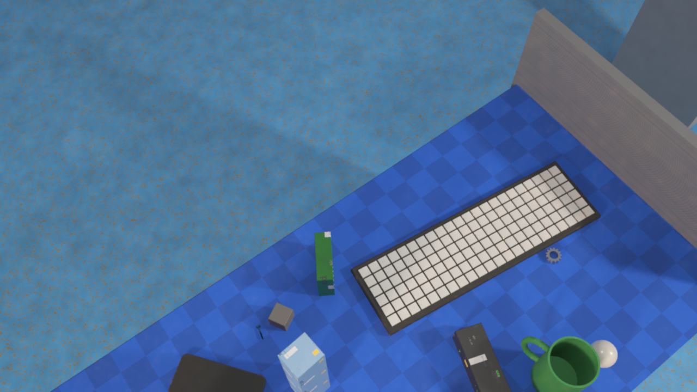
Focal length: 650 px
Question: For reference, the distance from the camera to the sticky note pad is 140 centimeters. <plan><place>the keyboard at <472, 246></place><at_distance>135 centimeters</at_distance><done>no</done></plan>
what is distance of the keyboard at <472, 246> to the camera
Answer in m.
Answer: 1.119 m

